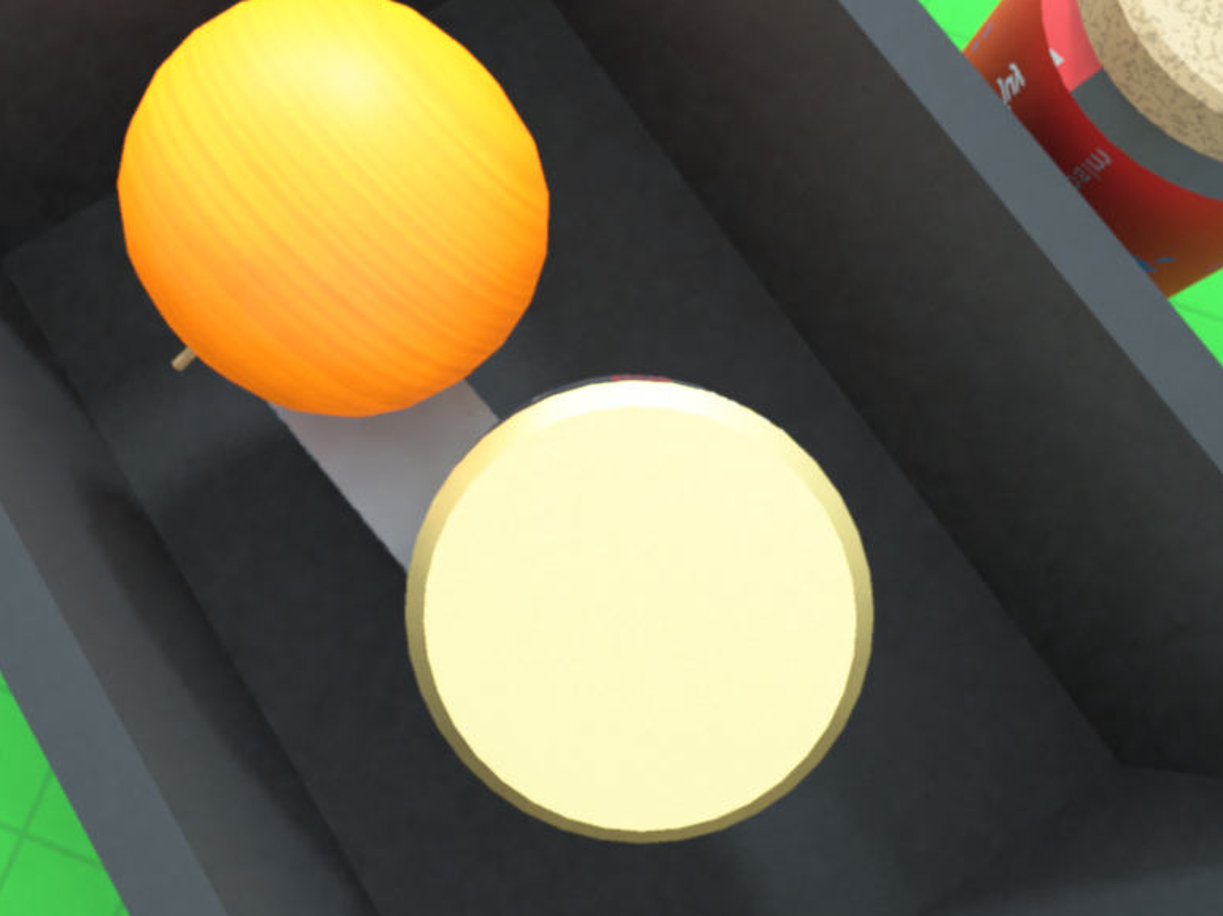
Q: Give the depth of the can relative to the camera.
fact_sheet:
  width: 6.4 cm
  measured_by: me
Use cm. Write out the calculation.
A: True span = 6.4 cm (from the question)
Edges: (446, 483), (832, 741)
Apparent span = sqrt((832 - 446)^2 + (741 - 483)^2) = 464 px
Focal length: about 1190 px
Distance = focal length * true span / apparent span = 1190 * 6.4 / 464 = 16.4 cm
